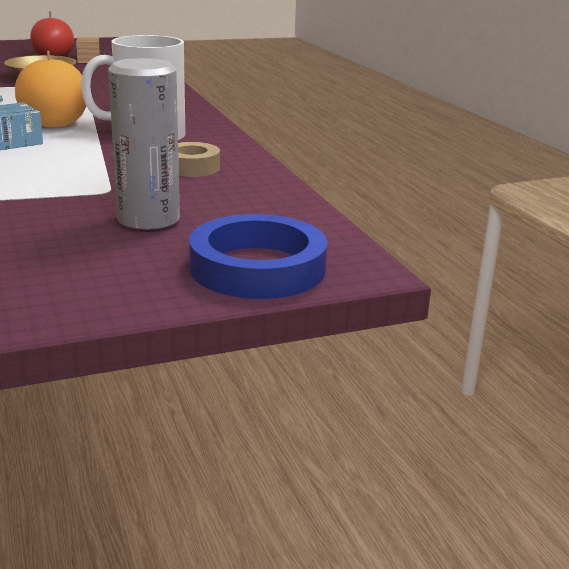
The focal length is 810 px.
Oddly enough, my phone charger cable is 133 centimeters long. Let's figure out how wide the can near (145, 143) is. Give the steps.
Depth ≈ 65.4 cm
Edges: (112, 146), (178, 143)
Size in pixels = √((178 − 112)² + (146 − 143)²) = 66 px
True size = depth × size in pixels ÷ focal length = 65.4 × 66 ÷ 810 = 5.3 cm
